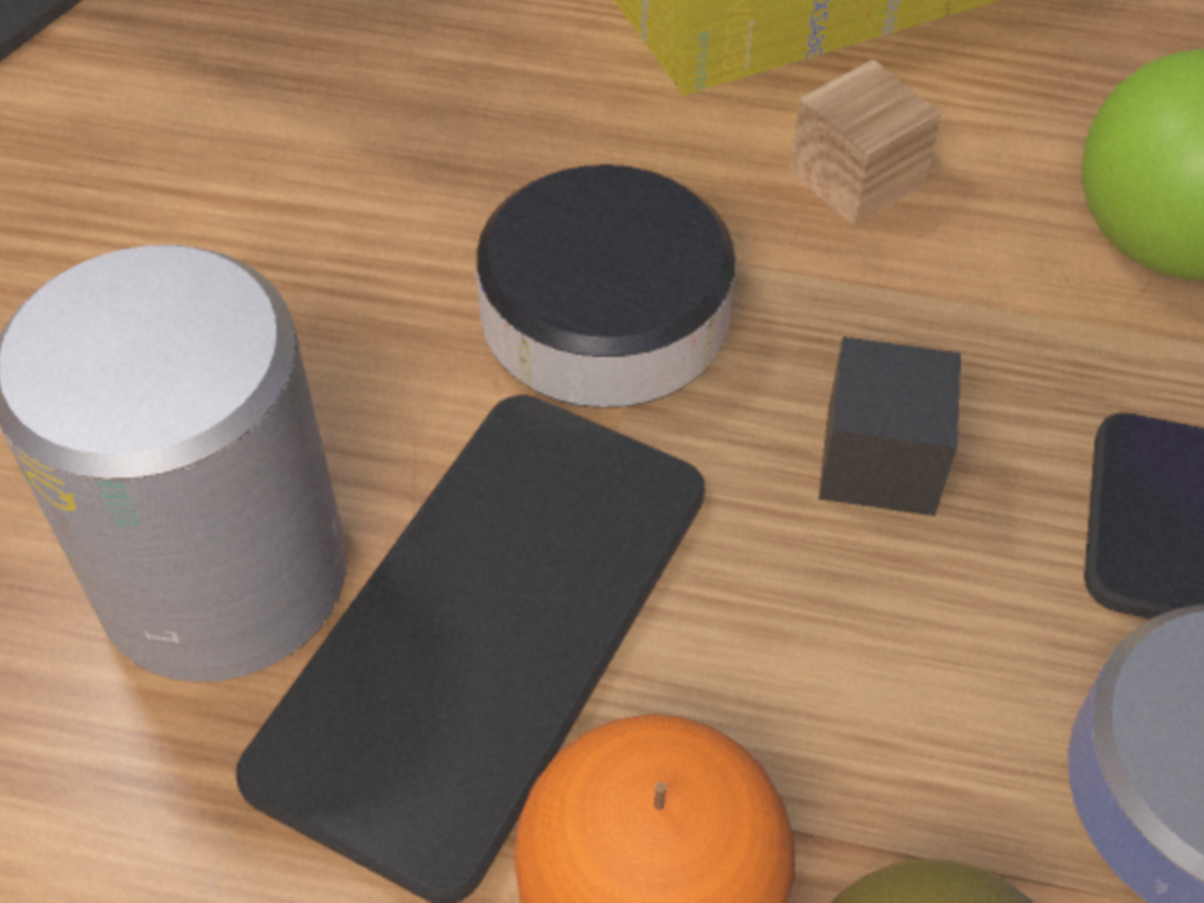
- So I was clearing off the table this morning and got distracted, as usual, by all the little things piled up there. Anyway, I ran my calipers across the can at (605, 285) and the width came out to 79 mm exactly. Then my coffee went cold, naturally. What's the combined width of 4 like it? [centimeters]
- 31.6 cm
